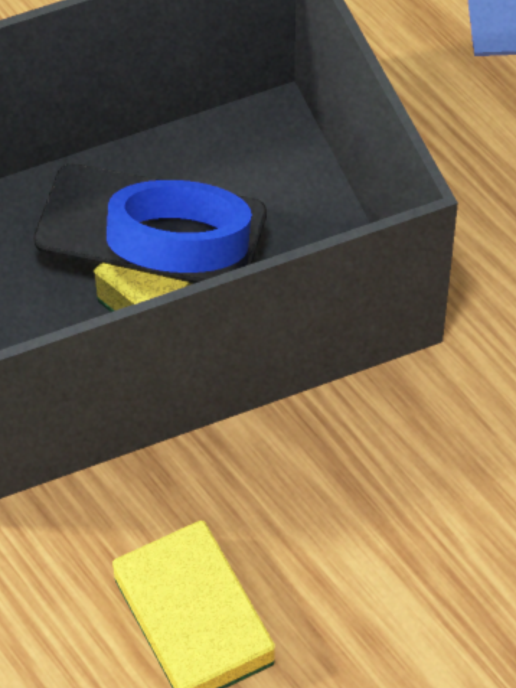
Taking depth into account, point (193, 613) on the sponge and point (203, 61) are 0.43 m apart.
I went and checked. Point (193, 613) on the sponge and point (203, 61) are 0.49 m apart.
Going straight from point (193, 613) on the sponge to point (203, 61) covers 0.49 m.
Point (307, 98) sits 2.05 m from the camera.
